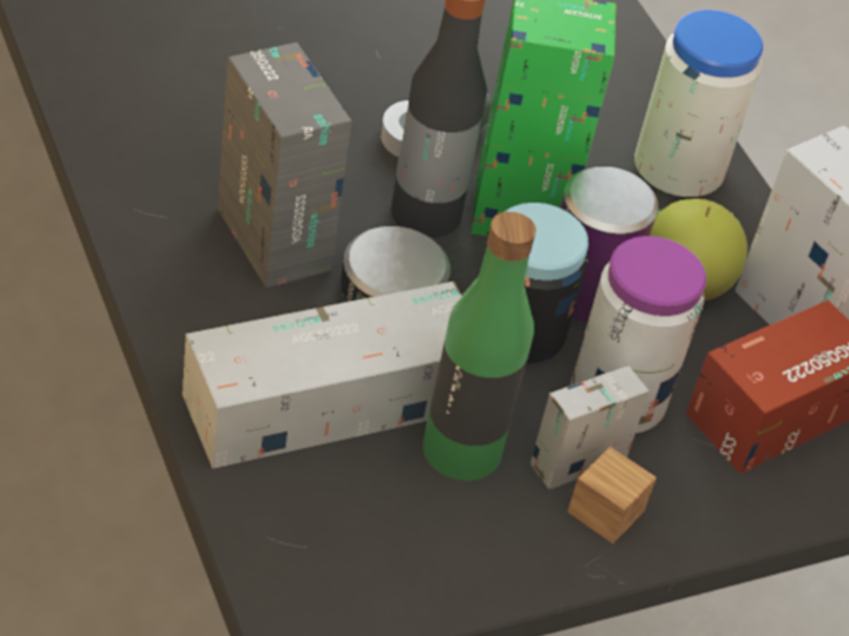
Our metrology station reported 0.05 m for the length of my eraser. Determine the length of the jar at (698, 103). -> 0.16 m
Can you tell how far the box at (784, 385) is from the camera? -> 1.4 m
